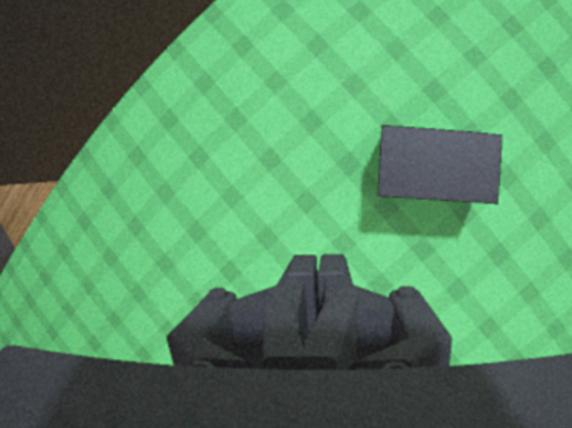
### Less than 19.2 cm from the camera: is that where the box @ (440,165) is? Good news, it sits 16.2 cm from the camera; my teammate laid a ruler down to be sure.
Yes

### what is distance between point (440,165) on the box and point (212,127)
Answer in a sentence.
I get 12.8 cm.

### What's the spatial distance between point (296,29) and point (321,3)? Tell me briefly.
Straight line: 2 cm.

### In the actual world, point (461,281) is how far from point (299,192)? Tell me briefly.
Straight line: 9.9 cm.

